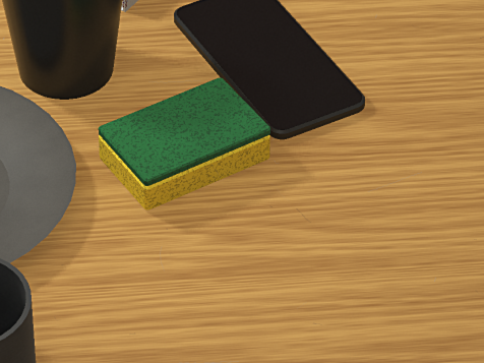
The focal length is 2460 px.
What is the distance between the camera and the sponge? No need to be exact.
1.6 m
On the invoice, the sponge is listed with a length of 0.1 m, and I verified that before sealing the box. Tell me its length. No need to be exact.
0.1 m
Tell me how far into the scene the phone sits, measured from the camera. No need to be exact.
1.7 m
